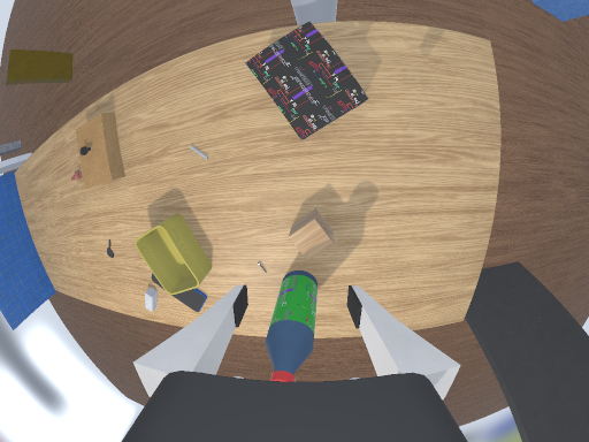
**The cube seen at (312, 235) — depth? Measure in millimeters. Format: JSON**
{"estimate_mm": 336}

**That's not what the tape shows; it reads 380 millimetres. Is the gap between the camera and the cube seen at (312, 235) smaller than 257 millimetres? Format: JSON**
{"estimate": false}

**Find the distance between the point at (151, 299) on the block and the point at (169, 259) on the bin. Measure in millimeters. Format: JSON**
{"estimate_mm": 164}

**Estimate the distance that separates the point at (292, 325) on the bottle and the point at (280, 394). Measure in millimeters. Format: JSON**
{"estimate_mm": 299}

